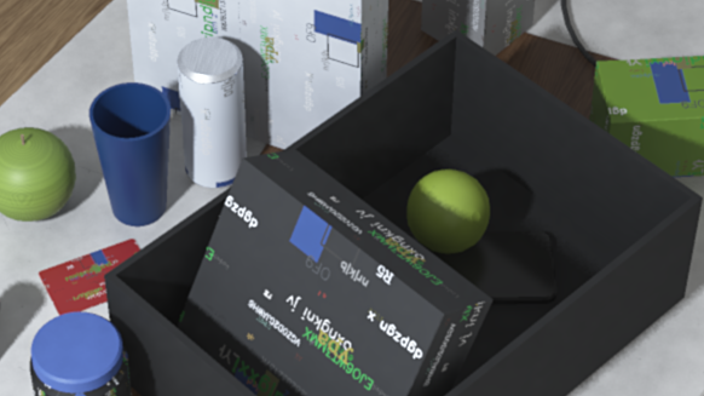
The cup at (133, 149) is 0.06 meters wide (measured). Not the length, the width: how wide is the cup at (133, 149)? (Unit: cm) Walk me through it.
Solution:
True size = 6.0 cm (as stated)
So the width is 6.0 cm.
